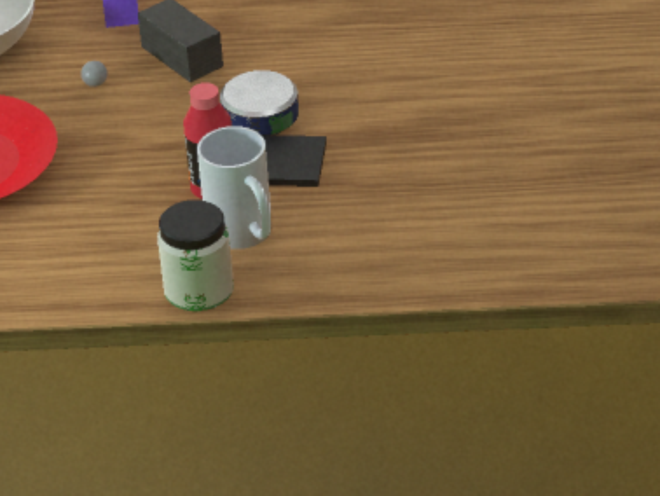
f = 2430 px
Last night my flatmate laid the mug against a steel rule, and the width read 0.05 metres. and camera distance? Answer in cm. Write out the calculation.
Real span = 5.0 cm (from the question)
Endpoints: (201, 191), (267, 184)
Span in pixels = √((267 - 201)² + (191 - 184)²) = 66 px
Depth = focal length · real span / span in pixels = 2430 · 5.0 / 66 = 184.1 cm
